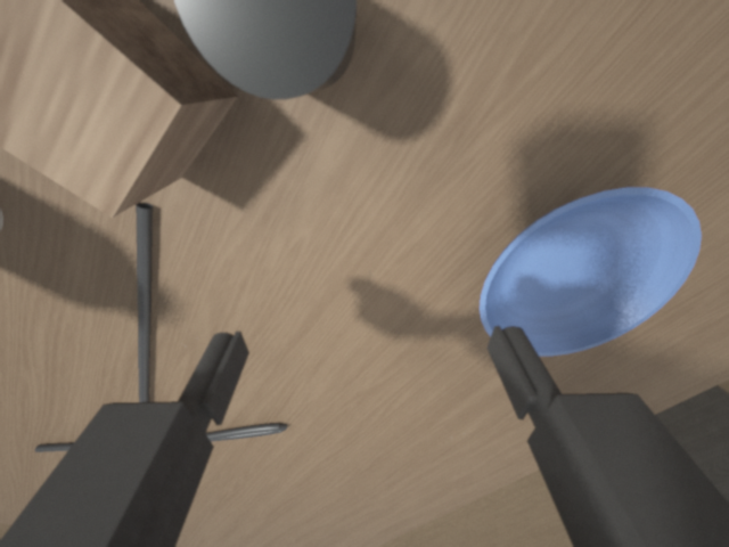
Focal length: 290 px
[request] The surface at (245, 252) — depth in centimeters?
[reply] 15.7 centimetres
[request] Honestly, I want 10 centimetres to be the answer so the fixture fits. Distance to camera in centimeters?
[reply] 15.7 centimetres
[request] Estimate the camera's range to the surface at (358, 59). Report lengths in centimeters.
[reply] 11.1 centimetres
